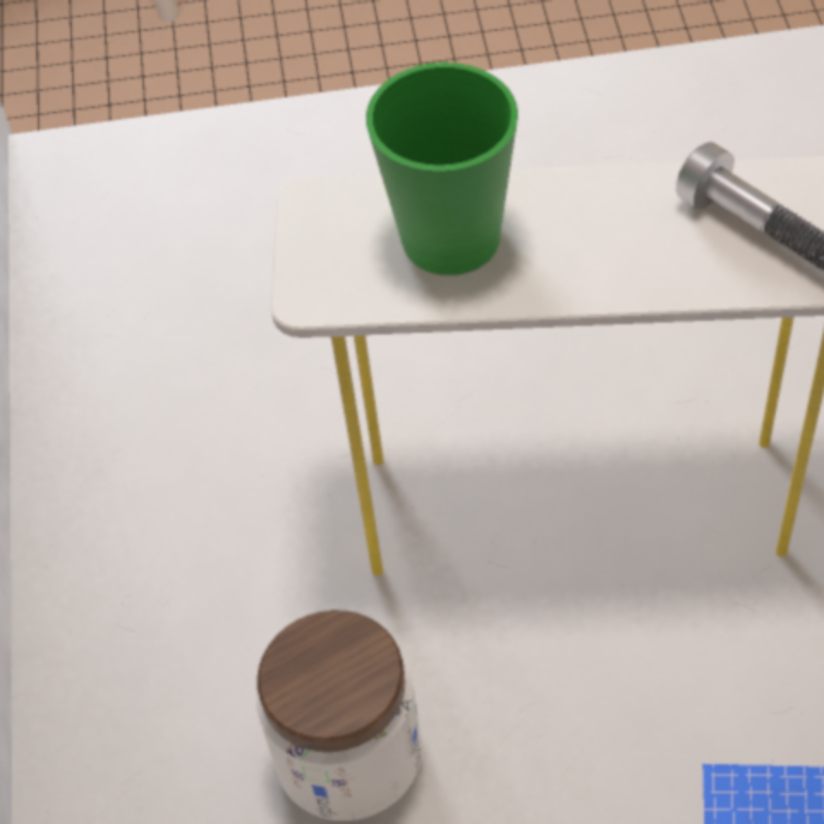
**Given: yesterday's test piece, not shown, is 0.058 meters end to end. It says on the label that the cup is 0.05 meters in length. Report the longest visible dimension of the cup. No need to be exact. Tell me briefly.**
You said it's 0.05 meters.

